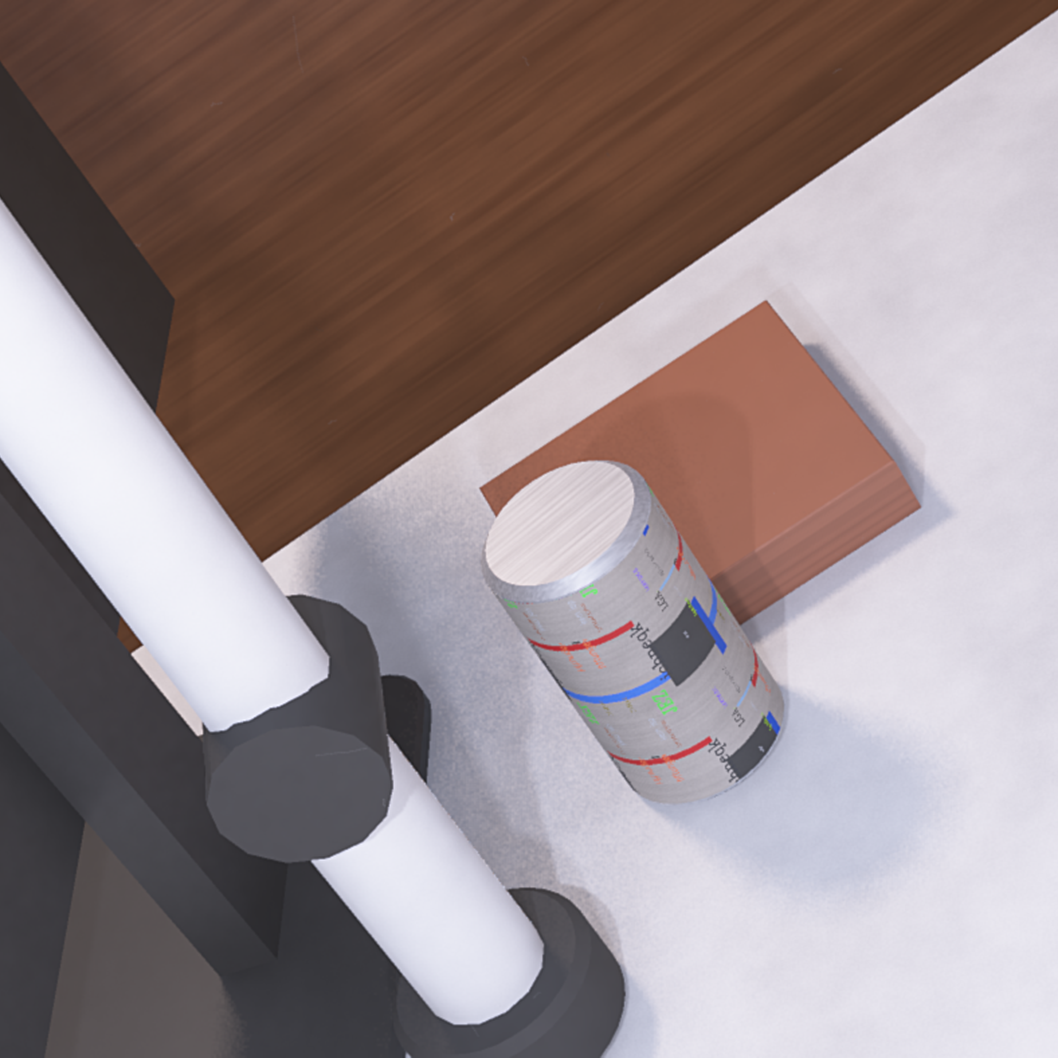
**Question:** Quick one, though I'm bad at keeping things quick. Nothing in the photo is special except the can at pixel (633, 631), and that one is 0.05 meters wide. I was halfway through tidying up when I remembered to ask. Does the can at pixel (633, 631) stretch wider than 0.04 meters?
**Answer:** yes

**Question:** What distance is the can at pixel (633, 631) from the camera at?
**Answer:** It's 0.93 meters away.

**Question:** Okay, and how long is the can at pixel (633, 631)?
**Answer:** 0.1 meters.

